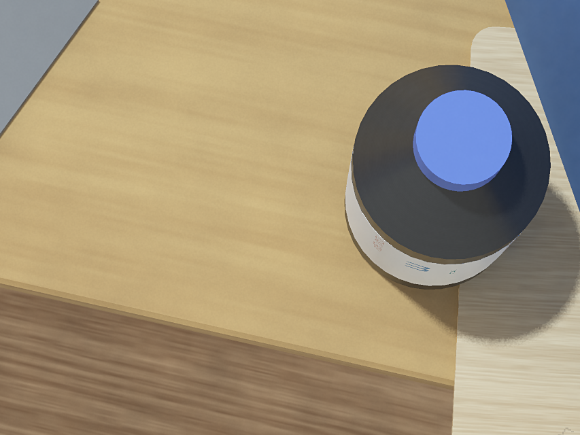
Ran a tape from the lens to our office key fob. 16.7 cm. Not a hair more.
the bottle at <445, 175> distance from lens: 53.1 cm.
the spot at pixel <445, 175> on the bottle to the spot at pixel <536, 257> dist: 14.5 cm.
